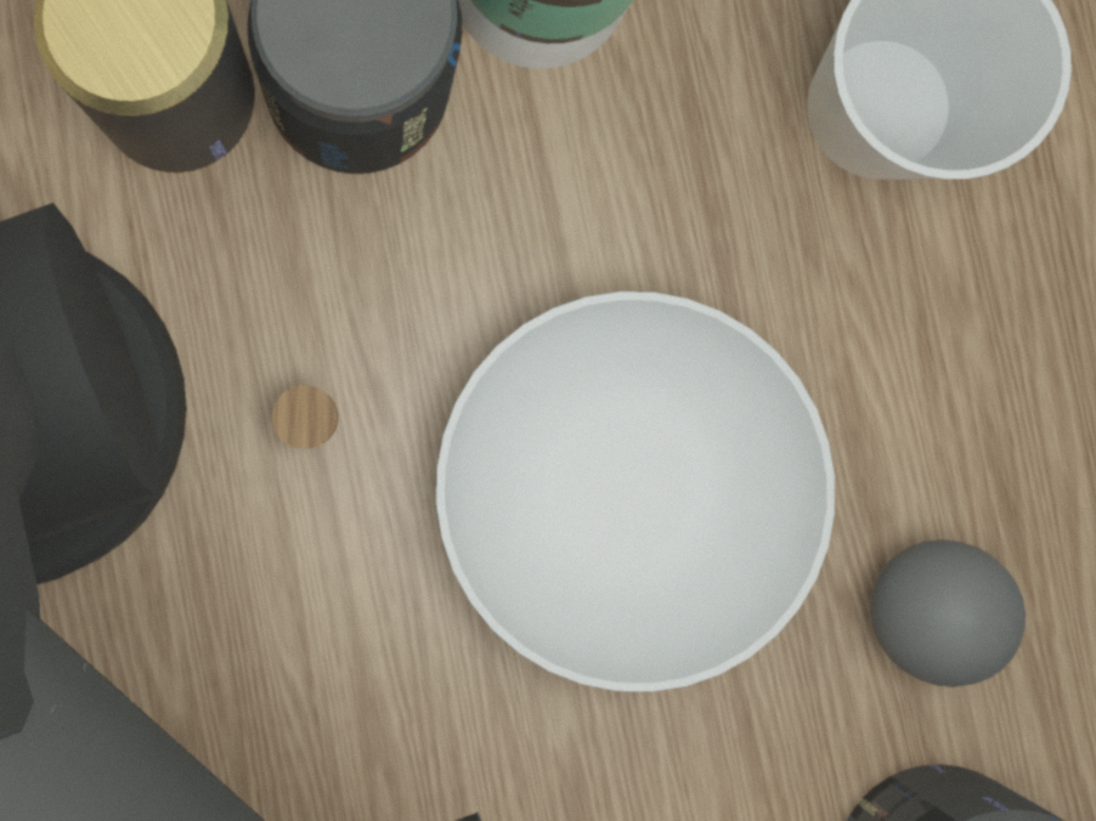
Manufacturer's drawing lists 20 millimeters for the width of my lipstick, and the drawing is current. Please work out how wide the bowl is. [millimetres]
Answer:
152
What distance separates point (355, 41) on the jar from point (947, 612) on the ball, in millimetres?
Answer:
304
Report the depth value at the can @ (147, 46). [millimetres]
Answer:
487
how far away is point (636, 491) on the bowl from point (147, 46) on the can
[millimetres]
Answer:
268
